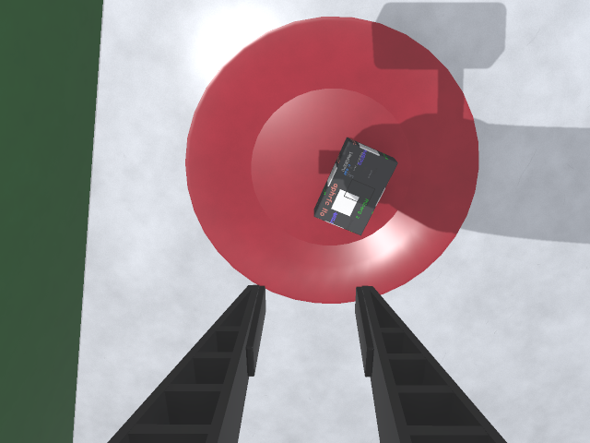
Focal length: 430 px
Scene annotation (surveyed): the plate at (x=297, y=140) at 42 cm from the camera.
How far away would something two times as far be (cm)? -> 84 cm
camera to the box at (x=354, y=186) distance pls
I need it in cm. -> 40.9 cm
